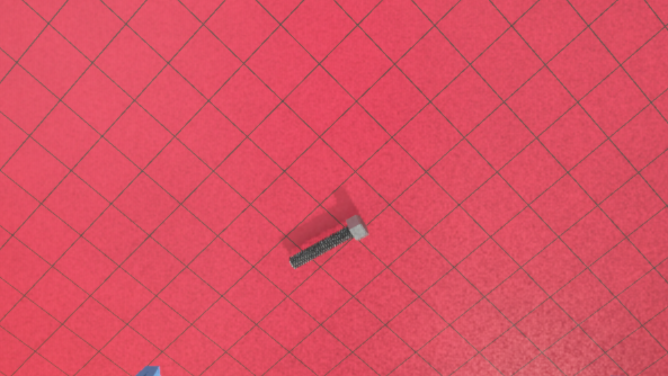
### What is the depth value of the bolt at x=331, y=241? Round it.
about 0.25 m

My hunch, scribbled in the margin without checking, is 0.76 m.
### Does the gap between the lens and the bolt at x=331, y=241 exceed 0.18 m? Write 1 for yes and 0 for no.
1

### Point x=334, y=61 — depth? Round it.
about 0.24 m

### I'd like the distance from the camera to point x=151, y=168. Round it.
about 0.25 m

